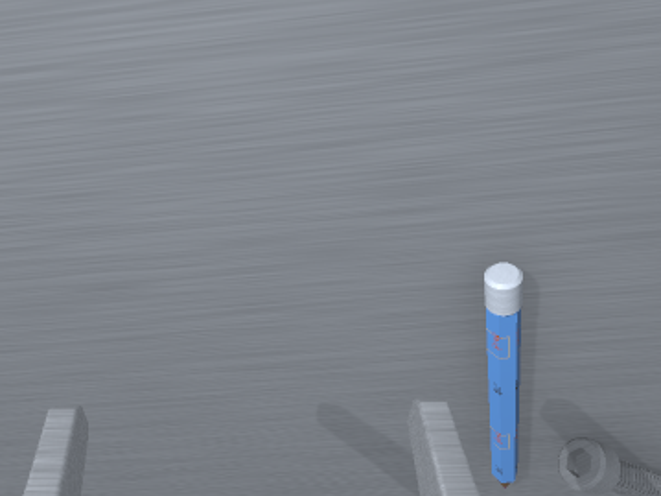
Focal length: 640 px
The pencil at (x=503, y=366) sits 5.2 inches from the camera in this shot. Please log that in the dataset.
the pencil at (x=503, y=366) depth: 5.2 inches
